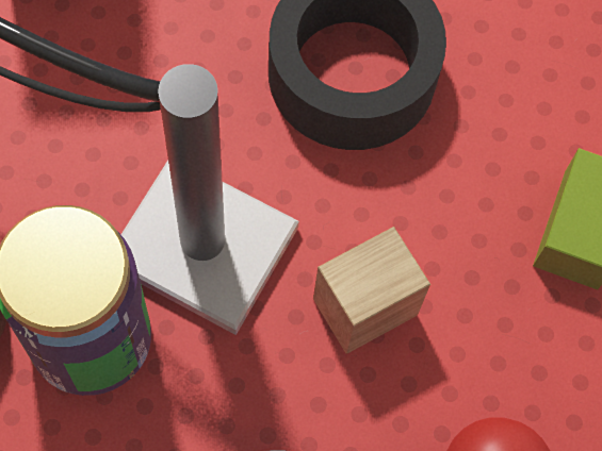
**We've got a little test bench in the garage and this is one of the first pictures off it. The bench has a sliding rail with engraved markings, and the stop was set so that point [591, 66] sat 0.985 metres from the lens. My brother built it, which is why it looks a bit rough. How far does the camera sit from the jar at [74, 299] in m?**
0.747

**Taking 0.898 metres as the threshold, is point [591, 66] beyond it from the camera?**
yes

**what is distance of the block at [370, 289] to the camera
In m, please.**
0.843

